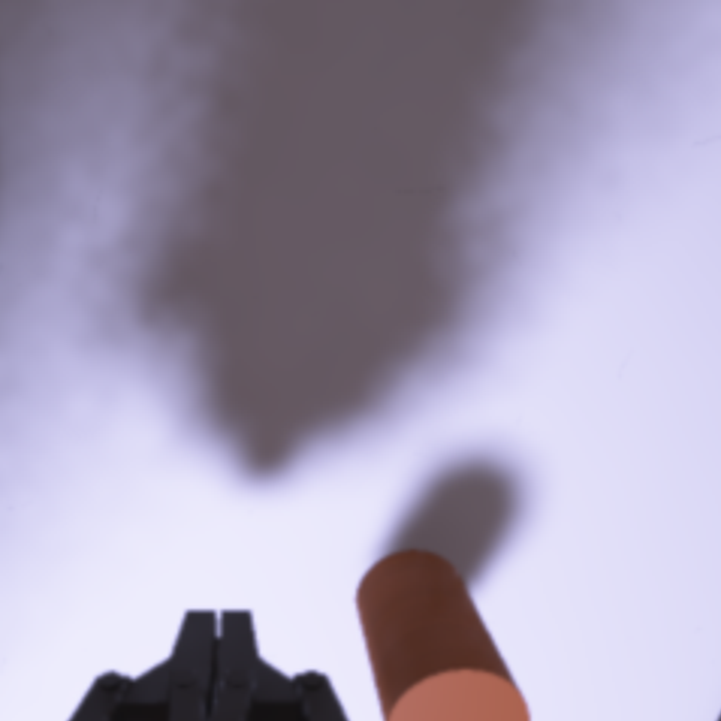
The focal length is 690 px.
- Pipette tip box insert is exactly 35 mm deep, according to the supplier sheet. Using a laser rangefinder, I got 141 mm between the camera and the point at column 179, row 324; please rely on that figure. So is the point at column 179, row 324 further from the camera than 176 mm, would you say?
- no
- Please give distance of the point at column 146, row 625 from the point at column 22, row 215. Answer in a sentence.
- The distance from the point at column 146, row 625 to the point at column 22, row 215 is 97 mm.
